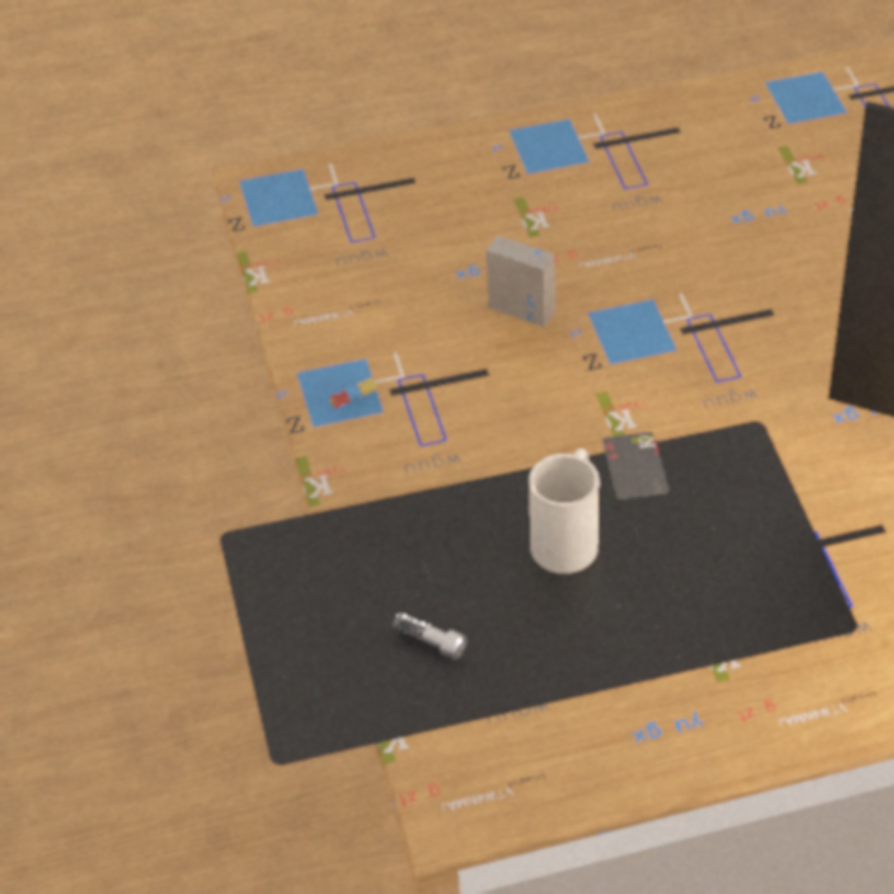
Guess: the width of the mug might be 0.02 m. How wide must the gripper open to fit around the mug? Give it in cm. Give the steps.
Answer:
Distance from the camera ~ 211.7 cm
Opposite edges: (531, 511), (596, 511)
Apparent span = 596 - 531 = 65 px
Focal length ~ 2210 px
Physical span = distance from the camera * apparent span / focal length = 211.7 * 65 / 2210 = 6.2 cm
